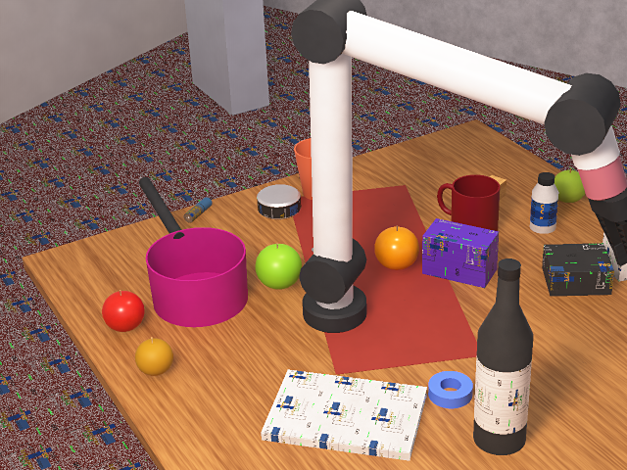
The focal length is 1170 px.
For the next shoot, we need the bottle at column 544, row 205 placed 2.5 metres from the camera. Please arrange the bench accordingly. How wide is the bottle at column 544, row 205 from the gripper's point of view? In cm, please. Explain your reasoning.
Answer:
Distance from the camera: about 215.6 cm
Opposite edges: (531, 202), (556, 203)
Size in the image = sqrt((556 - 531)^2 + (203 - 202)^2) = 25 px
Real size = distance from the camera * size in the image / focal length = 215.6 * 25 / 1170 = 4.6 cm
